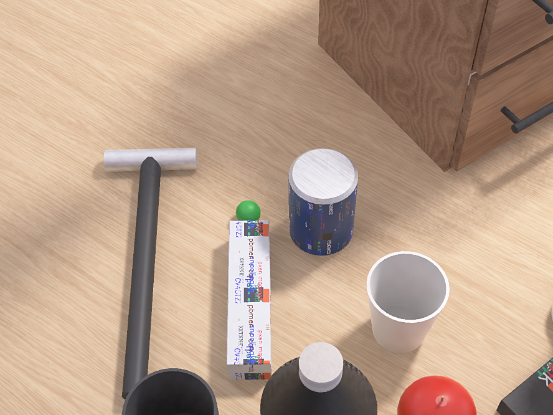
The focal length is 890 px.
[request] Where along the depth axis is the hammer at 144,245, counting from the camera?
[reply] 999 mm.
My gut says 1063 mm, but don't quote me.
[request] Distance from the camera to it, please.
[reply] 999 mm.
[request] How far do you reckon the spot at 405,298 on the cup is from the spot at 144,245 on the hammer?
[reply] 294 mm.
